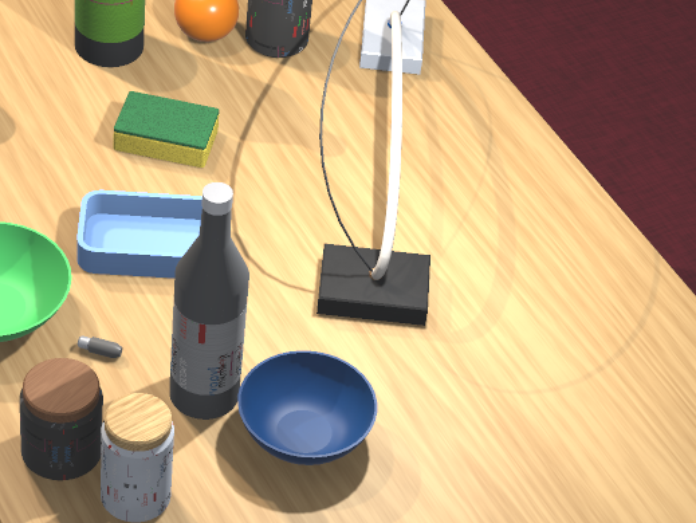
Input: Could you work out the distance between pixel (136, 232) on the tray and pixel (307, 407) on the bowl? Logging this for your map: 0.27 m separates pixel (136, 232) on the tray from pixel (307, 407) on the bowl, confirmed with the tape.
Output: I get 0.27 m.
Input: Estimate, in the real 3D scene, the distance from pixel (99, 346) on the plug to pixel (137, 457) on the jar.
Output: 0.21 m
